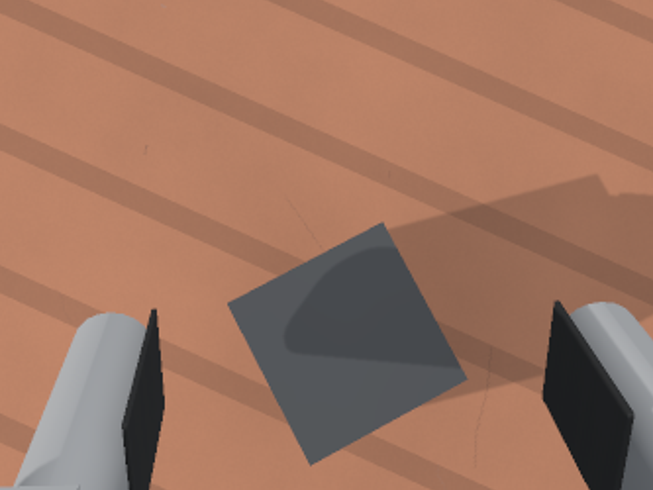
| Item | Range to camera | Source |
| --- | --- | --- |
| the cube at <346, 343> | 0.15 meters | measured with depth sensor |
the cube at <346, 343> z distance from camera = 0.15 meters.
